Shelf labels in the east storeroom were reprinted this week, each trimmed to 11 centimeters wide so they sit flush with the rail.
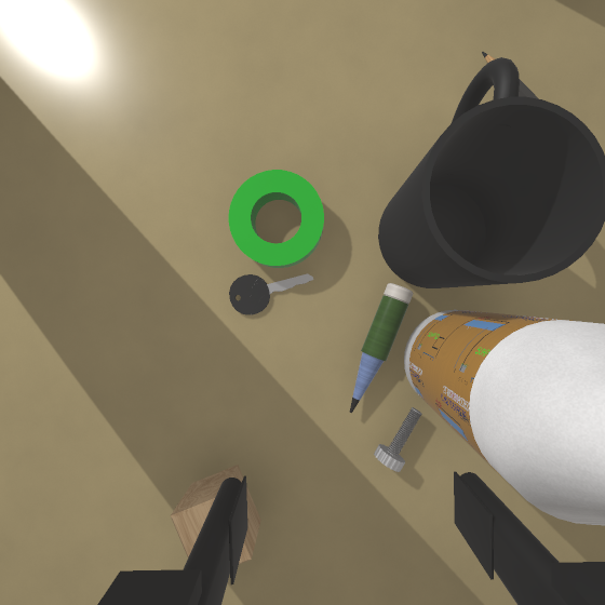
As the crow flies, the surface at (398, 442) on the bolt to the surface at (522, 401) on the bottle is 14 centimeters.
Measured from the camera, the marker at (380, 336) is 24 centimeters away.
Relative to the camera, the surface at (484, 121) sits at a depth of 16 centimeters.
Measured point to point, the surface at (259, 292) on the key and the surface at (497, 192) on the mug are 16 centimeters apart.
